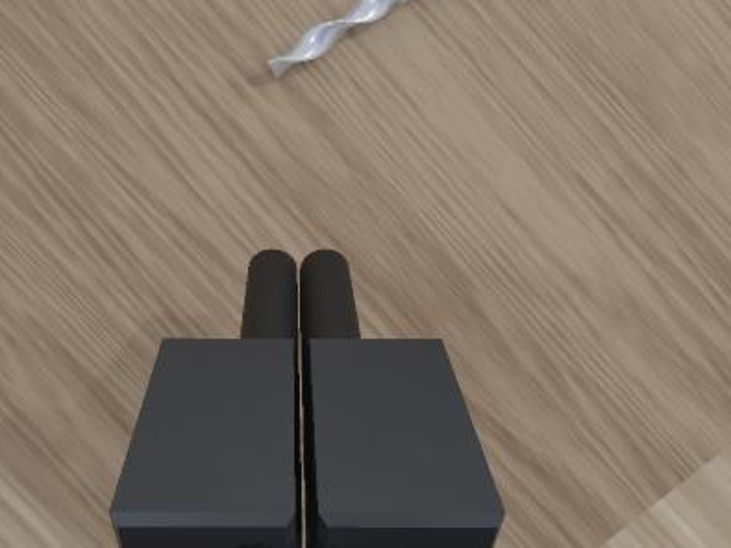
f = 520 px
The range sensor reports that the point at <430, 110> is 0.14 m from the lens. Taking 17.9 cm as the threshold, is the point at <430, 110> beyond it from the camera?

no

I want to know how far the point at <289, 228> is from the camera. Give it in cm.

14.2 cm

